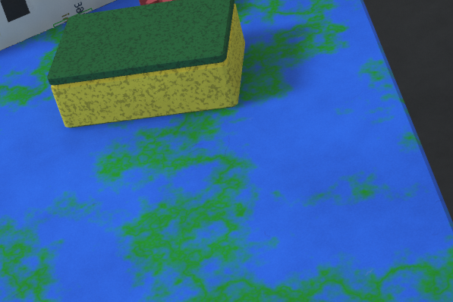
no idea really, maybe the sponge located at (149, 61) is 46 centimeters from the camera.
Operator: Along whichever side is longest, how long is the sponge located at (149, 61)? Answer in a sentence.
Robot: The overall length of the sponge located at (149, 61) works out to 11.4 centimeters.
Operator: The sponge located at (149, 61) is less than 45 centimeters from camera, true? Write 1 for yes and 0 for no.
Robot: 0
